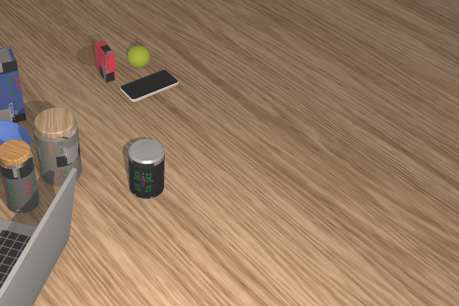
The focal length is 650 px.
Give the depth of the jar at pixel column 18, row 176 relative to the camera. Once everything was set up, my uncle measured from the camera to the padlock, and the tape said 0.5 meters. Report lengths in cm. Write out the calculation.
Actual size ≈ 6.4 cm
Opposite edges: (2, 179), (35, 172)
Size in pixels = sqrt((35 - 2)^2 + (179 - 172)^2) = 34 px
Depth = focal length * actual size / size in pixels = 650 * 6.4 / 34 = 122.4 cm
